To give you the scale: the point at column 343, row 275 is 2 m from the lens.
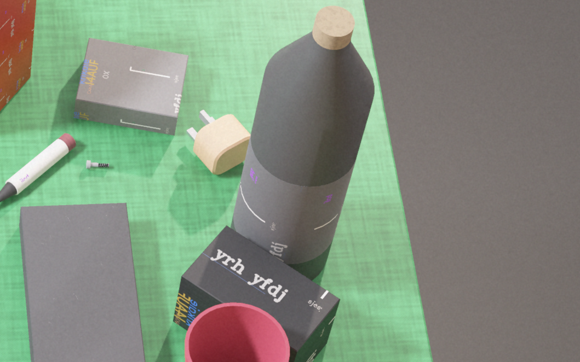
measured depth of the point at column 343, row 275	2 m
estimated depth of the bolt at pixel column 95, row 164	2.02 m
